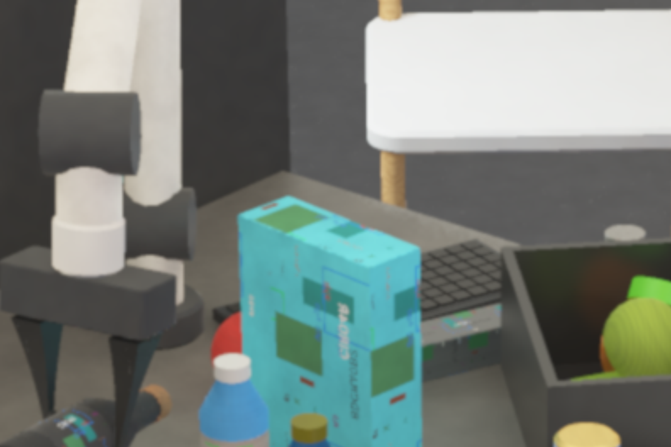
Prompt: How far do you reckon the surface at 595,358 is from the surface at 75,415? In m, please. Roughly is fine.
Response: 0.6m

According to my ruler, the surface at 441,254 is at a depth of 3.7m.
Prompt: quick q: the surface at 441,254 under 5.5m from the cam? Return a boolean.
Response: True

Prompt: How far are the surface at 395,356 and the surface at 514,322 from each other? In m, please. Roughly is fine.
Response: 0.2m

